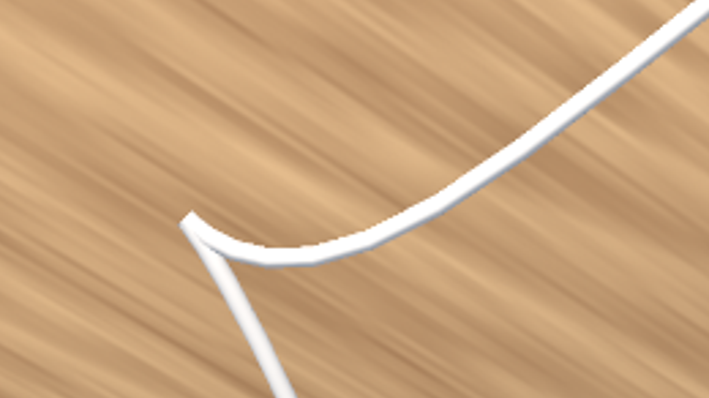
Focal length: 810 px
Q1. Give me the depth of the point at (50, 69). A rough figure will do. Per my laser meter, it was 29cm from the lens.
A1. 29cm

